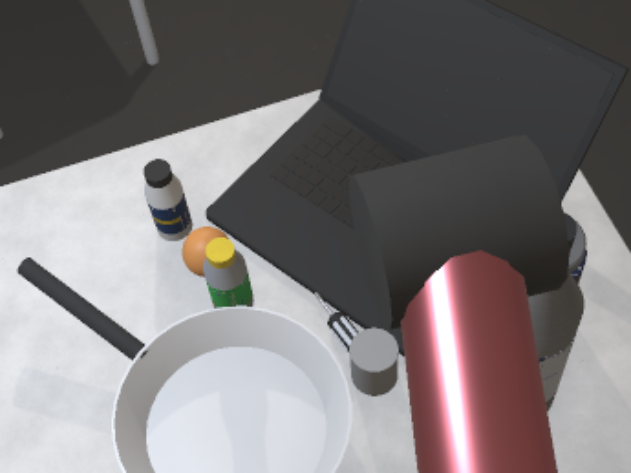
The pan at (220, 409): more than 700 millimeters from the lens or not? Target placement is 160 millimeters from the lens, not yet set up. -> yes
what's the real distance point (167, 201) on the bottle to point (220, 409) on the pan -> I get 234 millimeters.
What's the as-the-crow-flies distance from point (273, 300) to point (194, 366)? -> Around 115 millimeters, point to point.
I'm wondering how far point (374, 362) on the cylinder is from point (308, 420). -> Somewhere around 95 millimeters.
